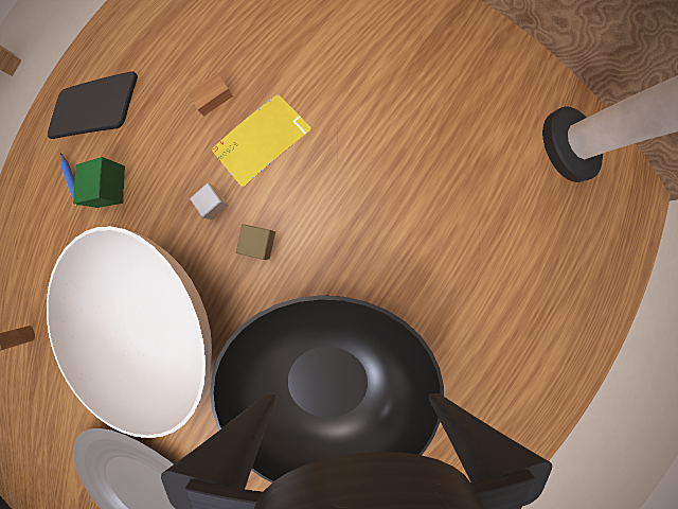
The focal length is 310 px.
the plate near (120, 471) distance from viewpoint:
271 mm.
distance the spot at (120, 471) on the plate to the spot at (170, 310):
277 mm.
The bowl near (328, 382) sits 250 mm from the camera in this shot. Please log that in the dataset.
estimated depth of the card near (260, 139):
250 mm.
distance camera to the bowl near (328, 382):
250 mm.
